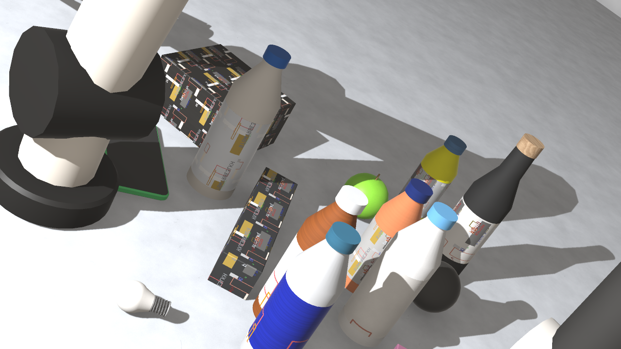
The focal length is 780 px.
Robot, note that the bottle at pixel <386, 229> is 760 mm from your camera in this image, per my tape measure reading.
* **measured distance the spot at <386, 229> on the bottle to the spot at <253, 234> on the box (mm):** 130
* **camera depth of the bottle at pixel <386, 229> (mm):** 760
